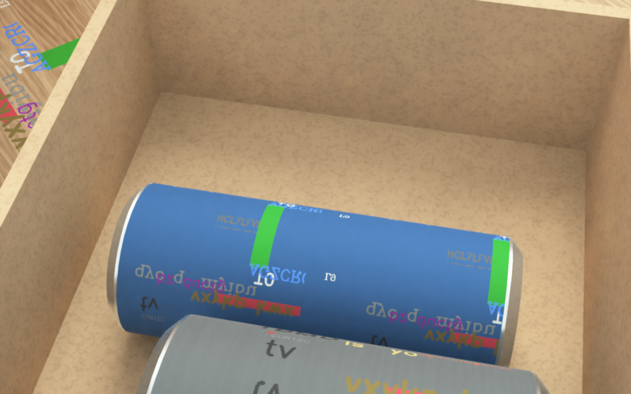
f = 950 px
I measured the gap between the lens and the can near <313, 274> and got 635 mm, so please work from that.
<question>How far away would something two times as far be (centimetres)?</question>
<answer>127</answer>
